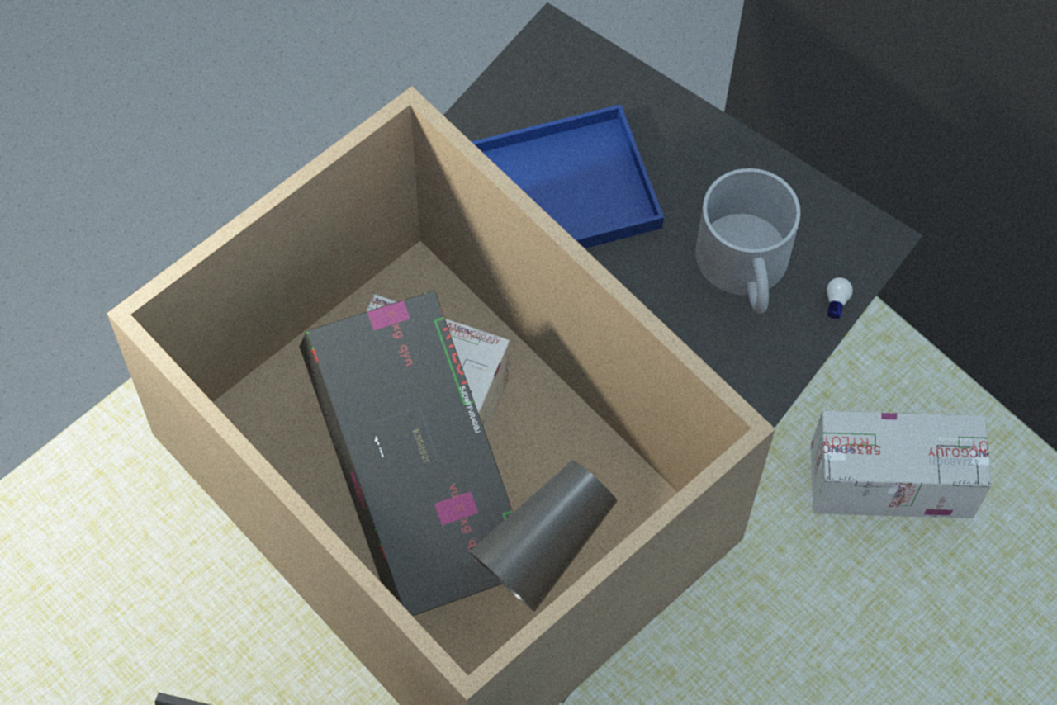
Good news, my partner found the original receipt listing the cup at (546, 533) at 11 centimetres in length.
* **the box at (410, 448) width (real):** 12 centimetres
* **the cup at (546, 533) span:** 11 centimetres
